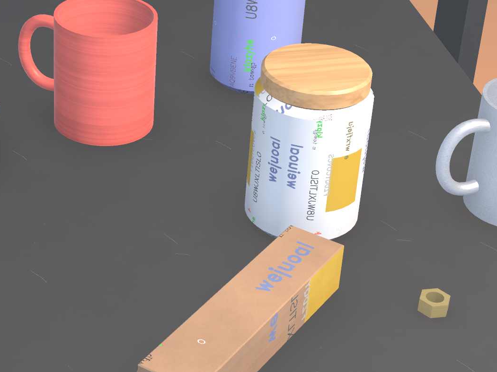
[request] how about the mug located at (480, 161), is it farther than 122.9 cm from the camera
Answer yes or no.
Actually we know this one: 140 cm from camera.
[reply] Yes
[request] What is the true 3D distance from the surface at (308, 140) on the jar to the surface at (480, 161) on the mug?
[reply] Around 21.3 cm
